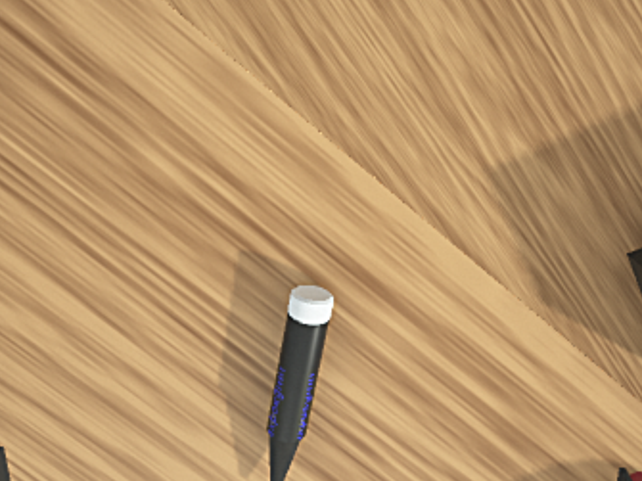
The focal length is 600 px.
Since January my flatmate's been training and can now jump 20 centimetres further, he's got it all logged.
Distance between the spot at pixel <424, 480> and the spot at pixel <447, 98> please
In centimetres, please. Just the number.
14

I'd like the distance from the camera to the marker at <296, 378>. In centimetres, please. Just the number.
20.1

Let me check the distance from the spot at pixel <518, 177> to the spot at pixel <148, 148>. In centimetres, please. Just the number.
12

